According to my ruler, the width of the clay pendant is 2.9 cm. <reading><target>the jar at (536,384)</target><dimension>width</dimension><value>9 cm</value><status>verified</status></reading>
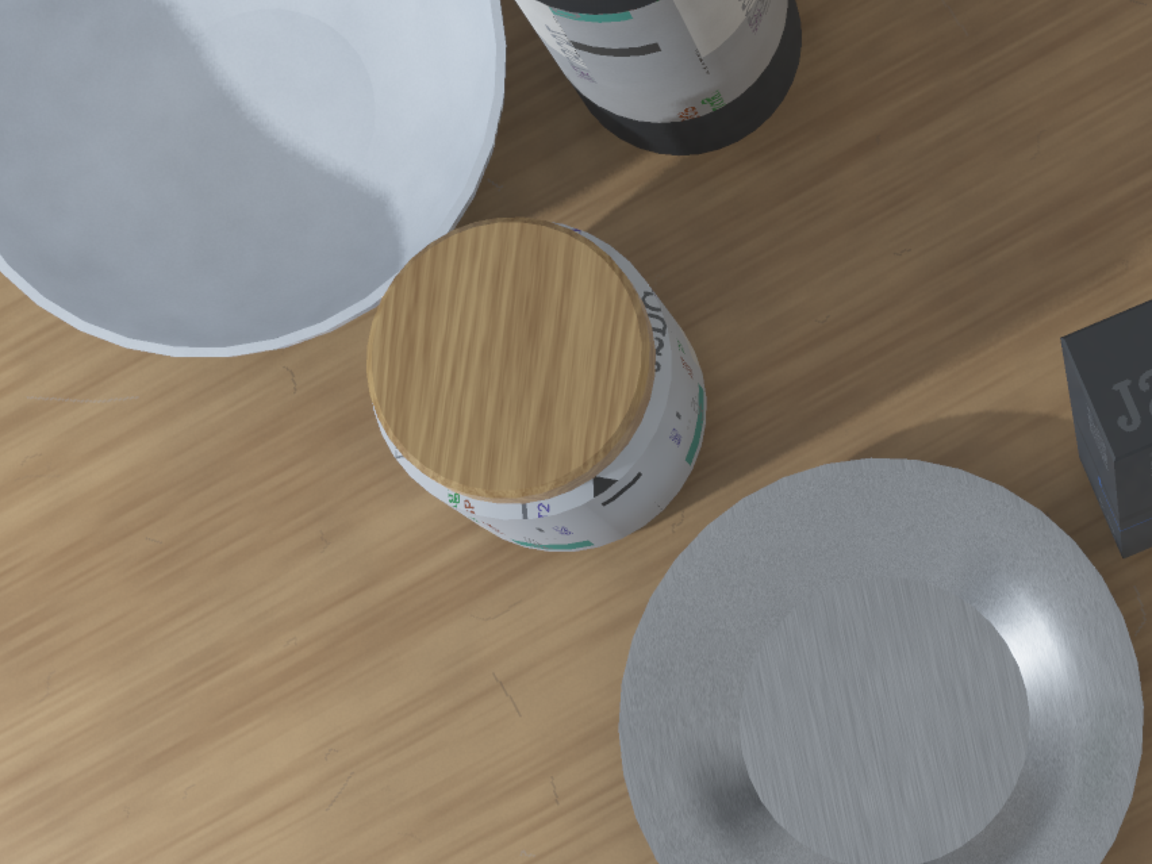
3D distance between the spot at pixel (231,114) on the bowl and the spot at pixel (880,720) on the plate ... 30 cm
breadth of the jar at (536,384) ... 9 cm
